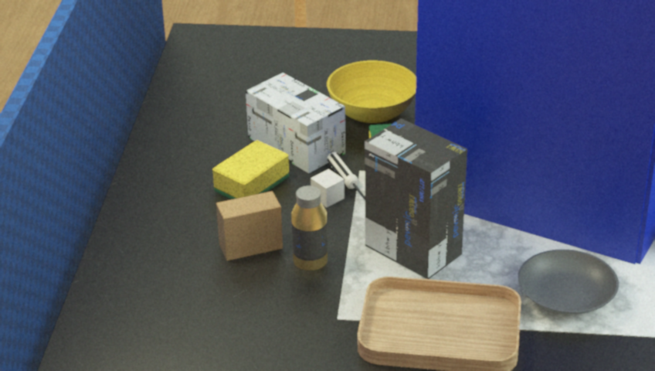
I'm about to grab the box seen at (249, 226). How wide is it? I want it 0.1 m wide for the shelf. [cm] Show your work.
Distance ≈ 176.4 cm
Edge pixels: (218, 232), (280, 219)
Size in pixels = √((280 - 218)² + (232 - 219)²) = 63 px
Focal length ≈ 1400 px
Actual size = distance × size in pixels / focal length = 176.4 × 63 / 1400 = 7.9 cm
